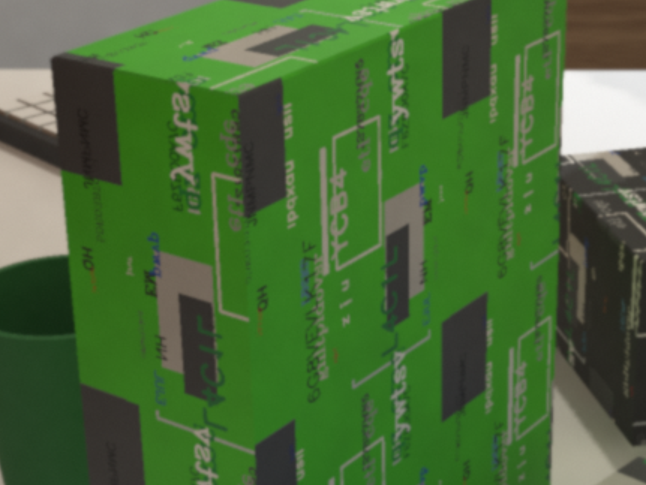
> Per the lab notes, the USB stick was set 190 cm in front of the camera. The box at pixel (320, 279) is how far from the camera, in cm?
44.7
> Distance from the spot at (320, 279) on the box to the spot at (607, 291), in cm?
24.4
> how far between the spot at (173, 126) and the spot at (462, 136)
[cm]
10.8
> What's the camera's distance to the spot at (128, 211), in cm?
43.9
